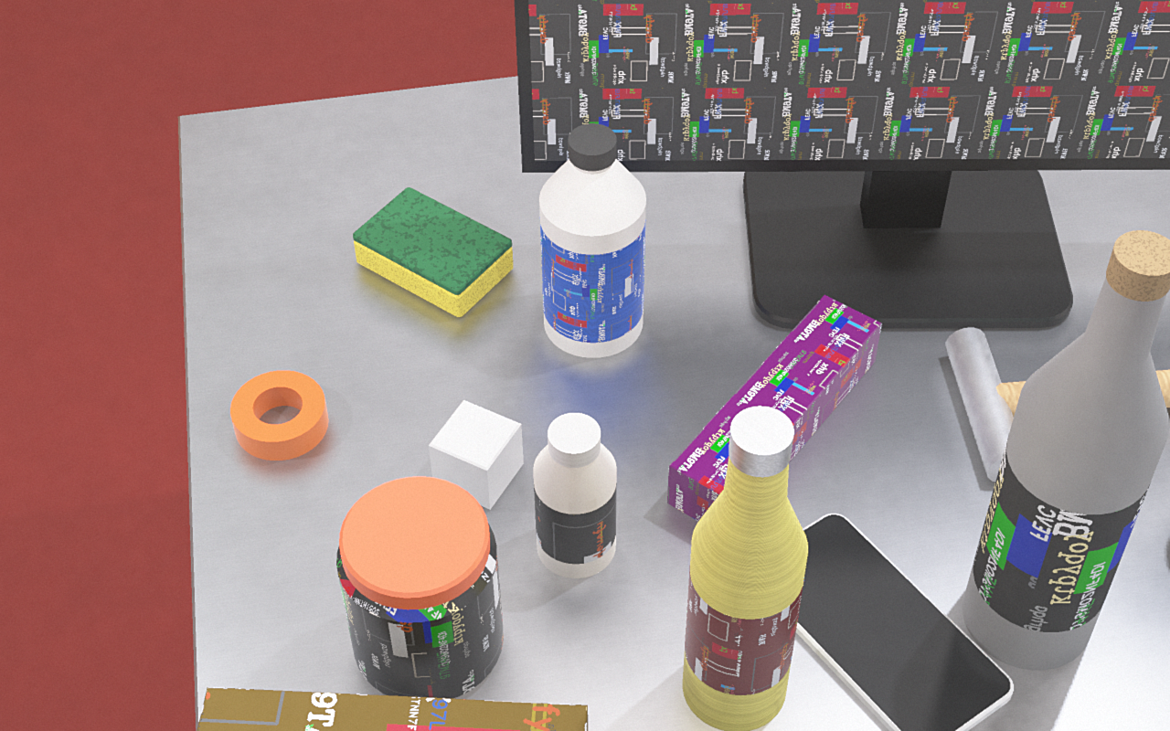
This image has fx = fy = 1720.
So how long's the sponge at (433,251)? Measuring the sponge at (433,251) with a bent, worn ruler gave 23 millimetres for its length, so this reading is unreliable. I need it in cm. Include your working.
Distance ~ 120.0 cm
Endpoints: (372, 217), (496, 284)
Size in the image = sqrt((496 - 372)**2 + (284 - 217)**2) = 141 px
True size = distance * size in the image / focal length = 120.0 * 141 / 1720 = 9.8 cm
